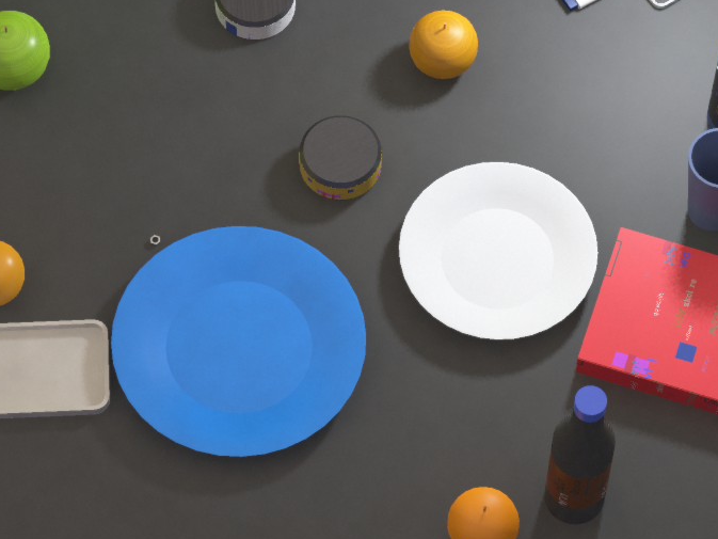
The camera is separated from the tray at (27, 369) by 3.5 m.
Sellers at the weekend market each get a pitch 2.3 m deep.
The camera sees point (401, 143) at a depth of 3.6 m.
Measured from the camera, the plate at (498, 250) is 3.5 m away.
